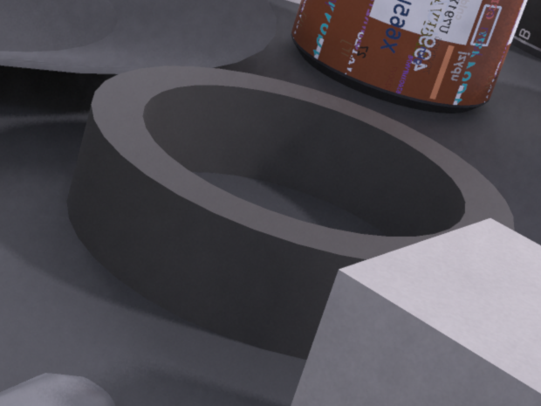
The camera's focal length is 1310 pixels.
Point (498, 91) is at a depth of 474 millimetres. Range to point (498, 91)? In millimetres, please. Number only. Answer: 474
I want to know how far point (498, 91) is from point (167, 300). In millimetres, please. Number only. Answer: 249
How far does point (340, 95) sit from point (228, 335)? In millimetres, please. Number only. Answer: 175
